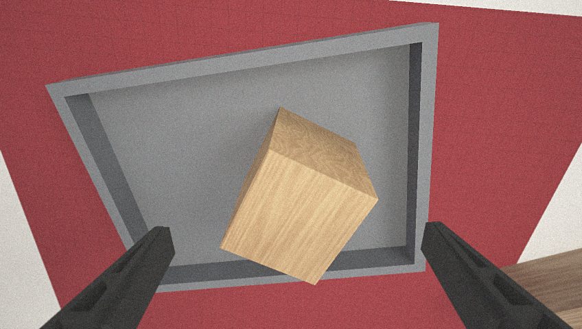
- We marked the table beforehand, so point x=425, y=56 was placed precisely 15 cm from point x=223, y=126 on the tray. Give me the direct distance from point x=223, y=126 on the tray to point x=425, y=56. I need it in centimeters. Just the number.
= 15
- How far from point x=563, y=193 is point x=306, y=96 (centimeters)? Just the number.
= 23
